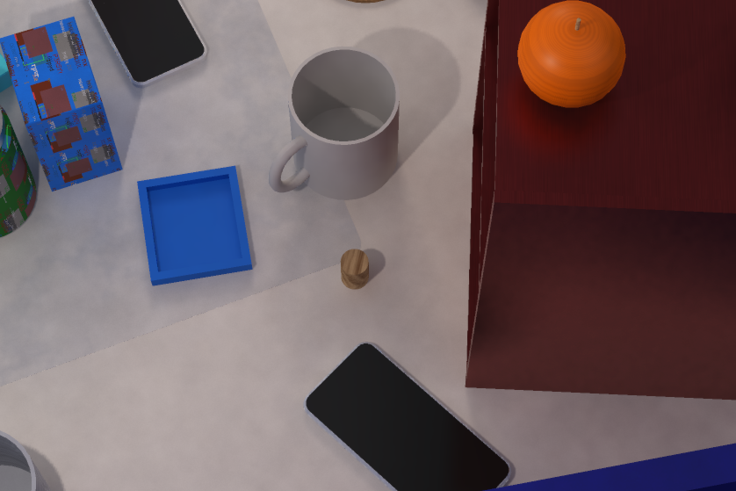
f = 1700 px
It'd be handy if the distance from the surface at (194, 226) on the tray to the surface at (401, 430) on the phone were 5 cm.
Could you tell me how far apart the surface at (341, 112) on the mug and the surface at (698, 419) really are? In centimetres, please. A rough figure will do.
39
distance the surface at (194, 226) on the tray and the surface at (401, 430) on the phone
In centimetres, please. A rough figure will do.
24
